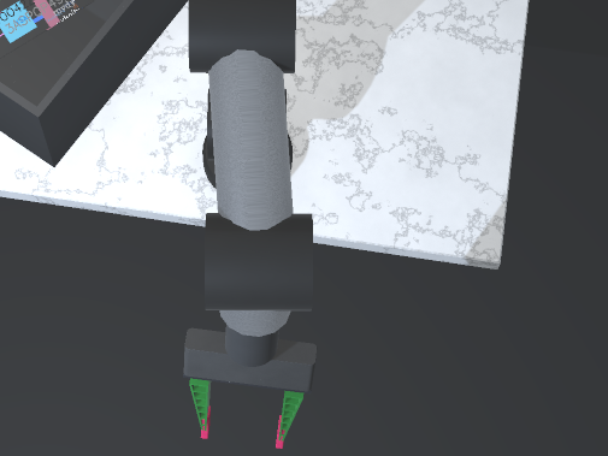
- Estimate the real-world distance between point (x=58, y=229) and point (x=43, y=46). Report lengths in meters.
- 0.9 m
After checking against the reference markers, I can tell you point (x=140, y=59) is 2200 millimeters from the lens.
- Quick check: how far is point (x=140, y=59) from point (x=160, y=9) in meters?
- 0.08 m
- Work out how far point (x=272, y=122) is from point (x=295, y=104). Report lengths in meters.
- 0.71 m
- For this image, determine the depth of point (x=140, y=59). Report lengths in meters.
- 2.2 m
